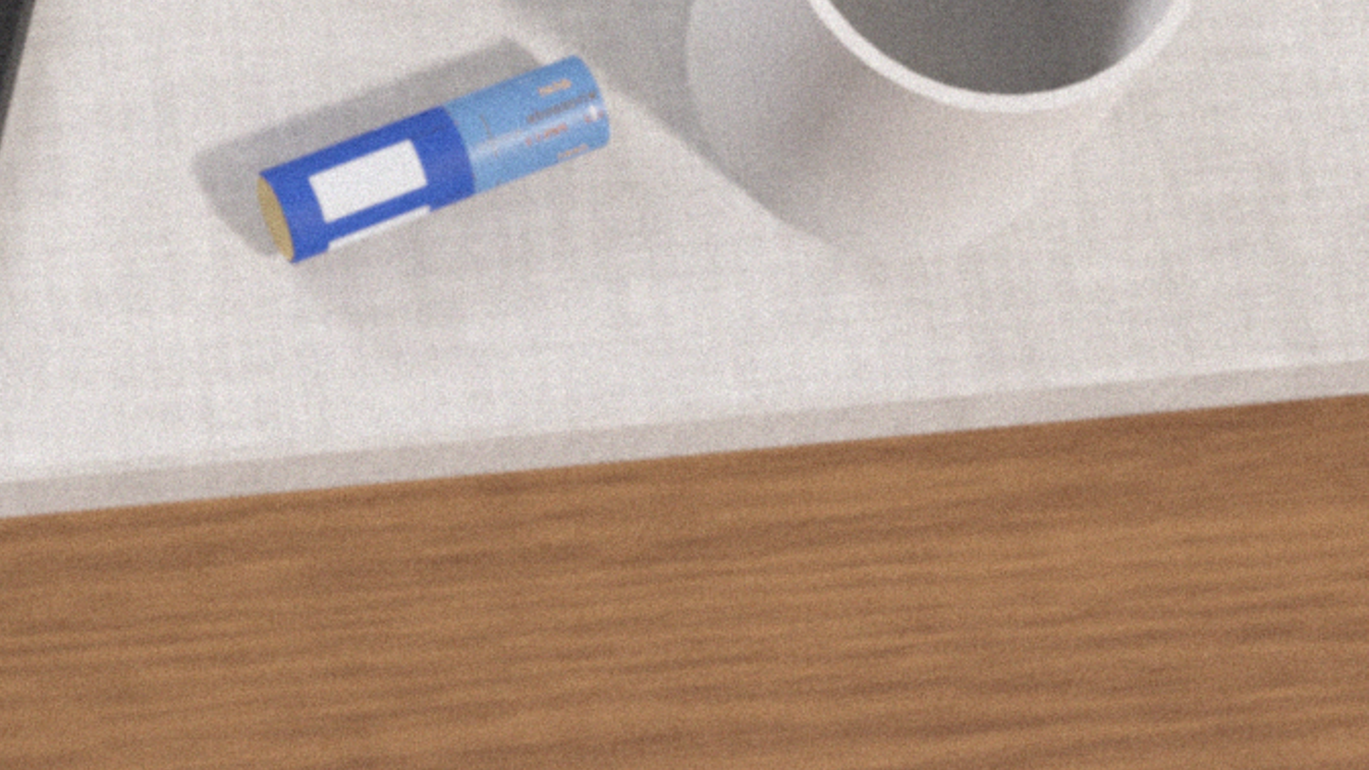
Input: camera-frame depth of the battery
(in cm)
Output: 77.2 cm.
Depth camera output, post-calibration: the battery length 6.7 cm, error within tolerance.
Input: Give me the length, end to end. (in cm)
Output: It's 6.7 cm.
